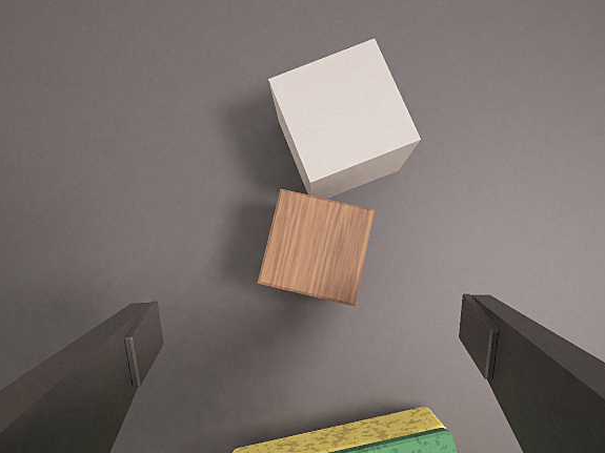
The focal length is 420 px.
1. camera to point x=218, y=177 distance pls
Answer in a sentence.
Point x=218, y=177 sits about 22.4 centimeters away.
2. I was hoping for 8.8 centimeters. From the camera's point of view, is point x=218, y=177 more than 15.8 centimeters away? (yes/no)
yes
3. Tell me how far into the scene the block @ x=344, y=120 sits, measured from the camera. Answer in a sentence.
The depth is 17.4 centimeters.
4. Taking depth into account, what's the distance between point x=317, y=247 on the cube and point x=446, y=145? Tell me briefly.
Looks like 9.9 centimeters.
